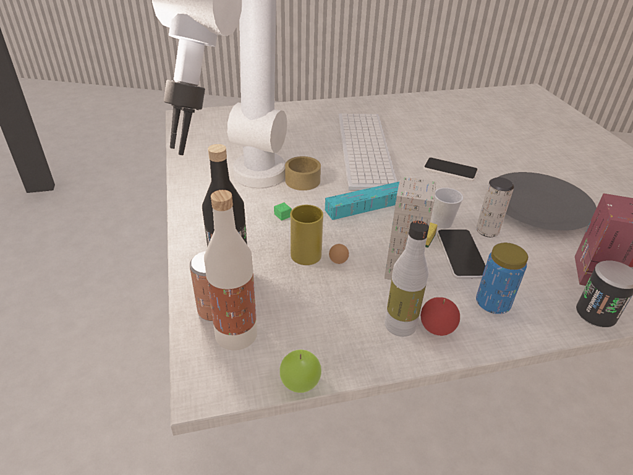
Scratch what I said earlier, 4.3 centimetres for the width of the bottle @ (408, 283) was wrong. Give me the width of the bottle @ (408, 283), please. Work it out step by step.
Distance from the camera ≈ 84.8 cm
Endpoints: (392, 274), (426, 282)
Size in pixels = sqrt((426 - 392)^2 + (282 - 274)^2) = 35 px
Focal length ≈ 500 px
Actual size = distance from the camera * size in pixels / focal length = 84.8 * 35 / 500 = 5.9 cm
